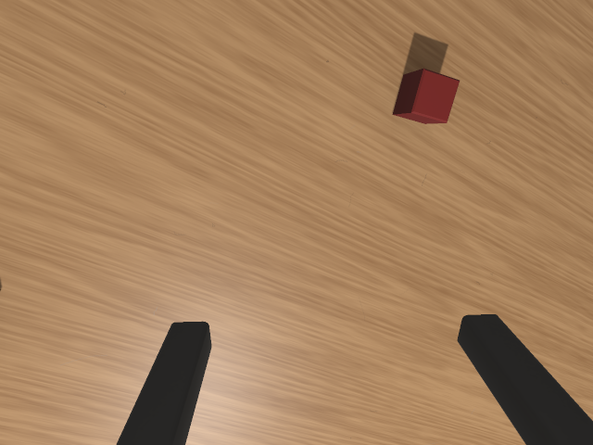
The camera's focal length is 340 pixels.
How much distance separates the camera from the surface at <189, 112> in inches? Approximately 8.7 in.
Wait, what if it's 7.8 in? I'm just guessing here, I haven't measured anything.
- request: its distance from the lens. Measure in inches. Approximately 8.7 in.
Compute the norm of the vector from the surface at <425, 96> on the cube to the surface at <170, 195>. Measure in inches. Approximately 7.2 in.
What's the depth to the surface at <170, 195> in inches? Approximately 9.1 in.
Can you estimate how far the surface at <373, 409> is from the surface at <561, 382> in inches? Approximately 8.5 in.
